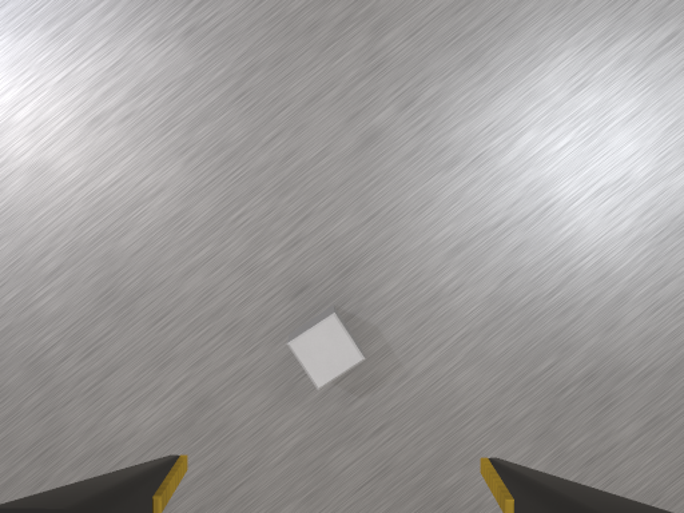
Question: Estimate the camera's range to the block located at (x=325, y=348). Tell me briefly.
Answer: Its depth is about 30.5 cm.

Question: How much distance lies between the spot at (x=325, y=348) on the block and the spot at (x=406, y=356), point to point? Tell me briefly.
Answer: They're about 5.9 cm apart.

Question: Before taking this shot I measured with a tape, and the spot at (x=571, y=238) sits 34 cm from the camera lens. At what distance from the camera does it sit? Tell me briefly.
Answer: The camera is 34 cm from the spot at (x=571, y=238).

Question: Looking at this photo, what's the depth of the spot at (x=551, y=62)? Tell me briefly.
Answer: It's 33.4 cm away.

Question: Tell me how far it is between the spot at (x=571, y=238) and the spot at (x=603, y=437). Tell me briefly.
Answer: I get 12.4 cm.

